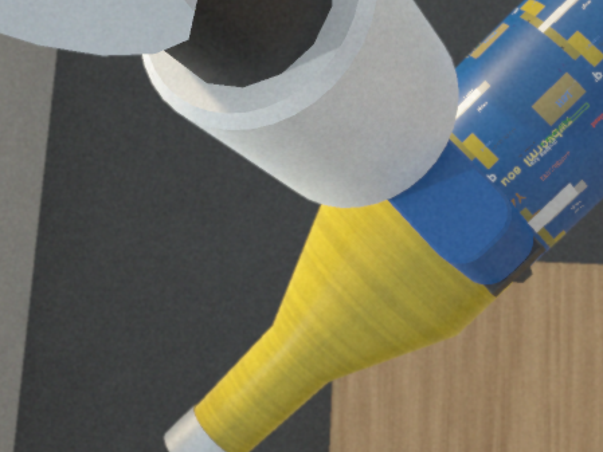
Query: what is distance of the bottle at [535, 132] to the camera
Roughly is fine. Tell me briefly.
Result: About 0.37 m.
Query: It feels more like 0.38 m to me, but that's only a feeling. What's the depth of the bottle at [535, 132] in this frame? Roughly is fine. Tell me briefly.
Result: Close to 0.37 m.
